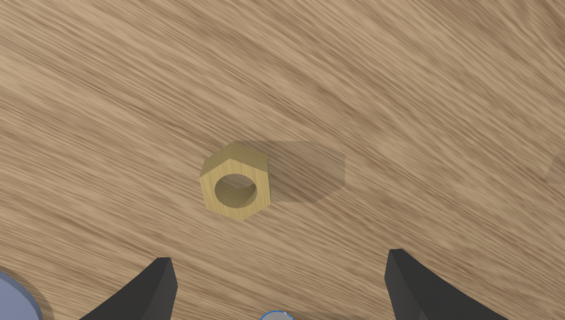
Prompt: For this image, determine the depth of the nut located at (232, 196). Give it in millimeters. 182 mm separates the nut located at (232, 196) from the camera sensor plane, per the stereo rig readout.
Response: 182

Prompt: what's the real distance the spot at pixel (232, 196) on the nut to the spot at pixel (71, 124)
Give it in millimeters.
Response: 83

